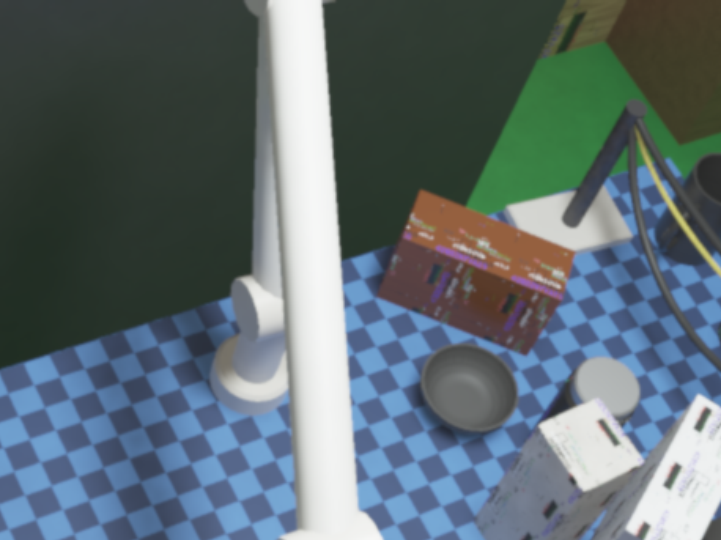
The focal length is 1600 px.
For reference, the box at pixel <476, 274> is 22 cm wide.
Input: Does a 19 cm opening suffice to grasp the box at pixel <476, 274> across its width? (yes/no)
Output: no
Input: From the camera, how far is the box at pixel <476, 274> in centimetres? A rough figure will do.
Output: approx. 205 cm
